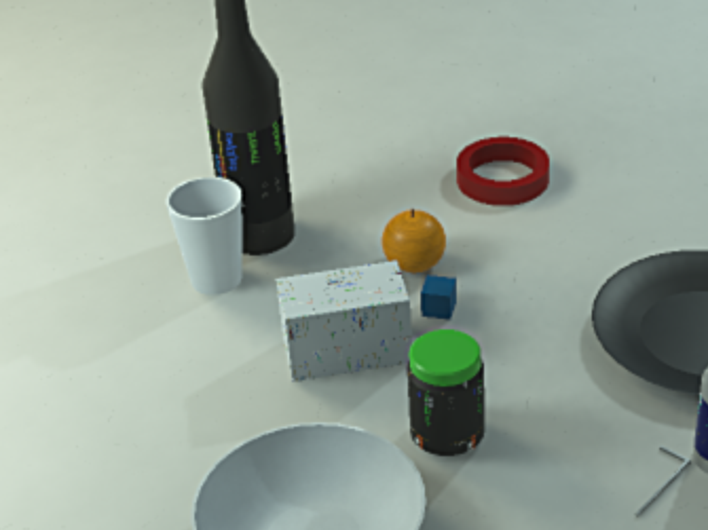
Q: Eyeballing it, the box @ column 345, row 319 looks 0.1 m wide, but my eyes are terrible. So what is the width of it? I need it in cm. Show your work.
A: Depth ≈ 133.3 cm
Endpoints: (284, 330), (407, 311)
Span in pixels = √((407 − 284)² + (330 − 311)²) = 124 px
Focal length ≈ 1450 px
Physical span = depth × span in pixels ÷ focal length = 133.3 × 124 ÷ 1450 = 11.4 cm
